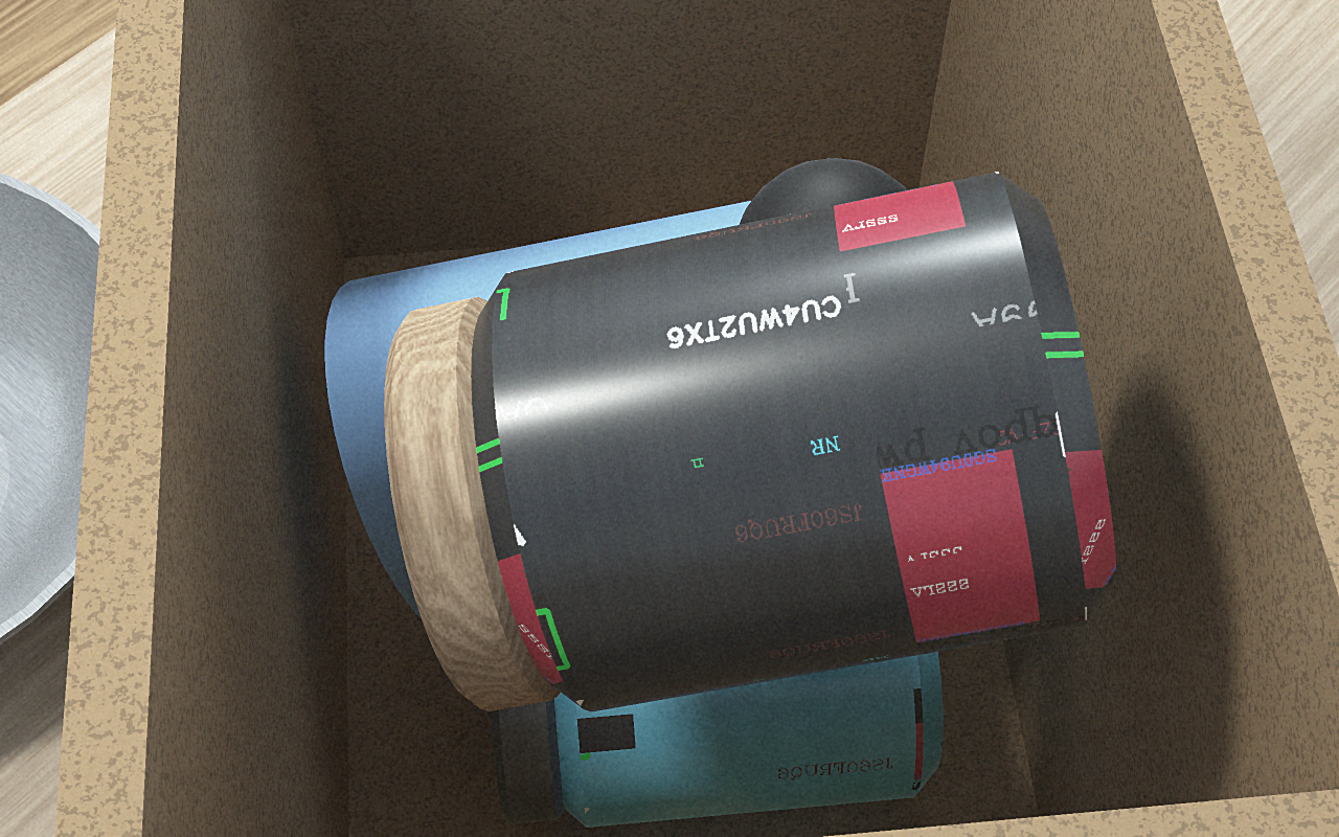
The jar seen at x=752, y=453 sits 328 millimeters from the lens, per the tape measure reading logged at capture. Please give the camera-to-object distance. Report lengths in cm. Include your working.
Depth = 32.8 cm (given)
No estimate is needed, so the answer is 32.8 cm.
